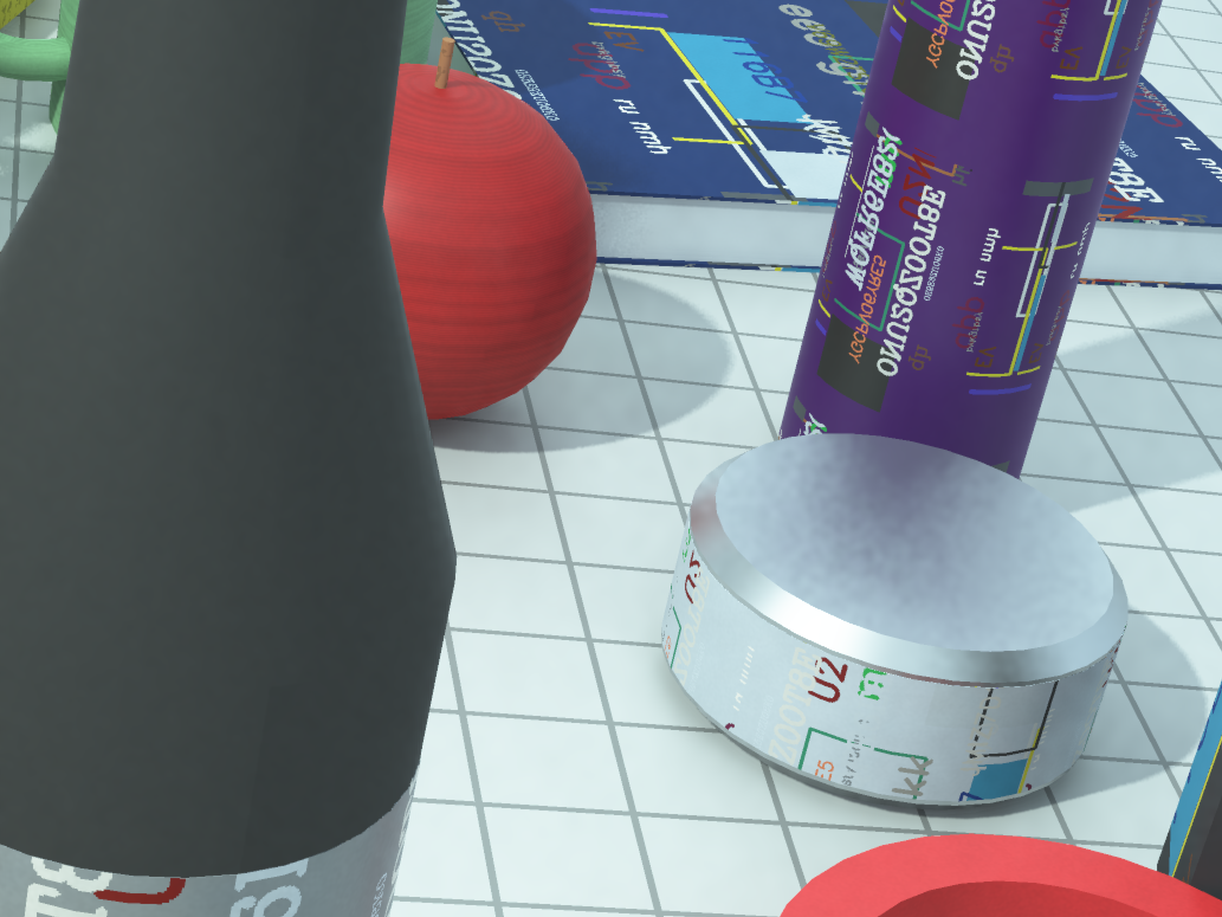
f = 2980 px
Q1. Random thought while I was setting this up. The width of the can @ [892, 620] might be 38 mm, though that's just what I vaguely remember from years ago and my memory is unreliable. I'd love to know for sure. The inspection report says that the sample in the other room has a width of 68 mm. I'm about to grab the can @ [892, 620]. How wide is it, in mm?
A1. 82 mm

